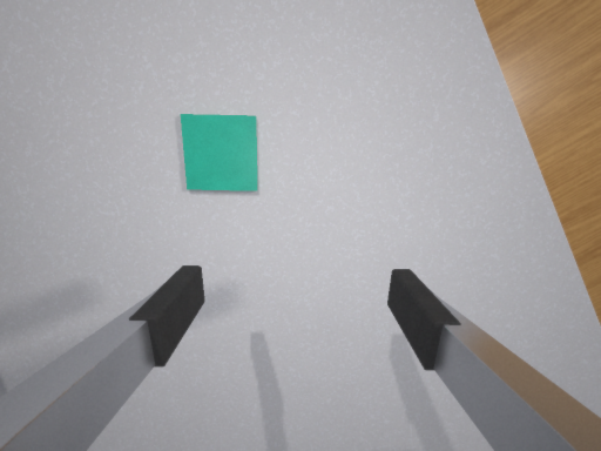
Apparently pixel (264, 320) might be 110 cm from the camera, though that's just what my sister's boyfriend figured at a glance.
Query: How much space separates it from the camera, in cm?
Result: 19.6 cm
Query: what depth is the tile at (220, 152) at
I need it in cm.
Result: 16.3 cm
